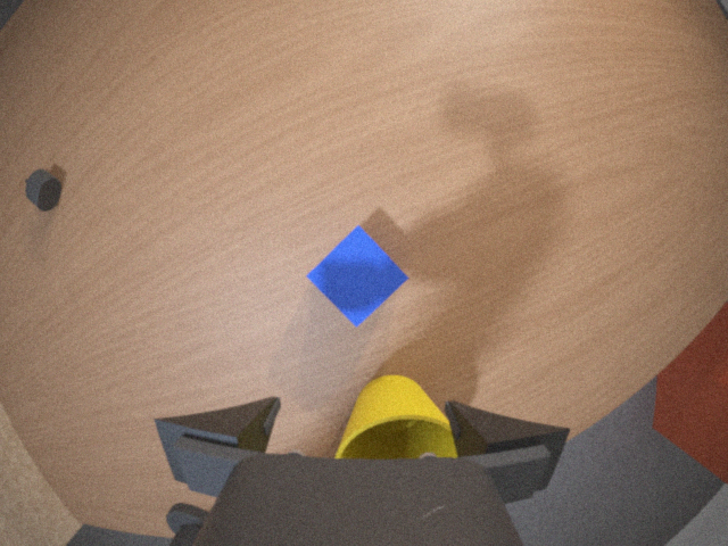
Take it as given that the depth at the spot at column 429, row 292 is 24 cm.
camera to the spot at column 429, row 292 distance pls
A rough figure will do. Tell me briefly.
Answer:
Based on your figure, 24 cm.
